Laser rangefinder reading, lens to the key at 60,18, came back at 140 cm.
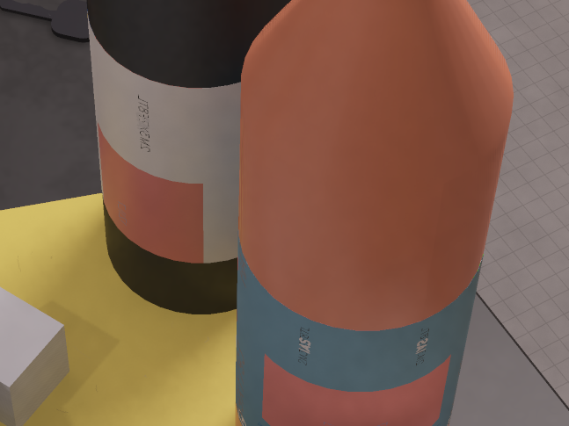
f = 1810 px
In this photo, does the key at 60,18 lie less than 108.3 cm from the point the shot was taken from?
nope
